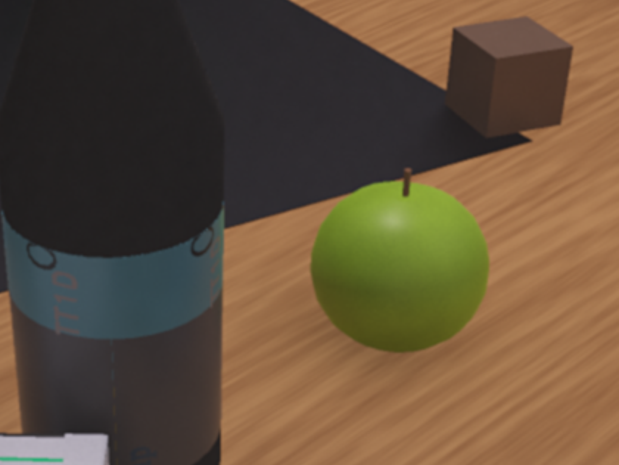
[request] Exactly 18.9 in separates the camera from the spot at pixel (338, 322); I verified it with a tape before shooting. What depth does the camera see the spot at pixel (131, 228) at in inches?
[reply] 12.8 in.
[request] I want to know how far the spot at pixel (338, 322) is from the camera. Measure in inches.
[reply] 18.9 in.
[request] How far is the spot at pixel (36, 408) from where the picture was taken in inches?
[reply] 14.3 in.
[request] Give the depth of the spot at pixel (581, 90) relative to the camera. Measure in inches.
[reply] 27.7 in.
